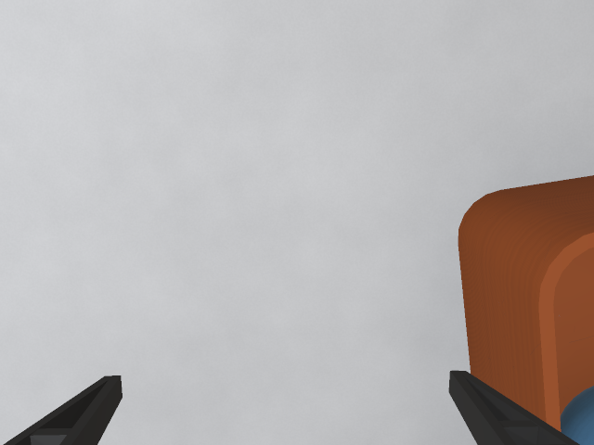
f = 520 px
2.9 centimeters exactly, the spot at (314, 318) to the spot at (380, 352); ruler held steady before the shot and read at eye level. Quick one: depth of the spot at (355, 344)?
19.7 centimeters
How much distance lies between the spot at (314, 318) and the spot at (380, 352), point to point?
2.9 centimeters
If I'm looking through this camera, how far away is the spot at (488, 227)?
16.4 centimeters
